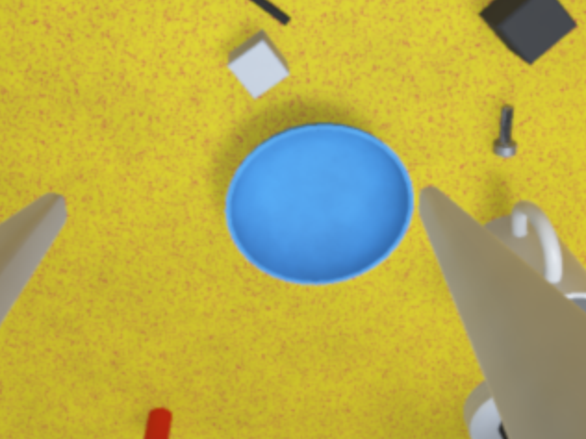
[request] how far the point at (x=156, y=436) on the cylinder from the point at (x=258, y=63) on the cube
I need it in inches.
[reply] 12.5 inches
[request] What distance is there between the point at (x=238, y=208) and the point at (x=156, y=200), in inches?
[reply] 2.4 inches
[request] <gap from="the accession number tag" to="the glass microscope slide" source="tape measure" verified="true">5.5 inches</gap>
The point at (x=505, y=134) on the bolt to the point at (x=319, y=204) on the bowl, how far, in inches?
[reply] 5.1 inches
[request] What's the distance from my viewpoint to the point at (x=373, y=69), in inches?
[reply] 13.2 inches
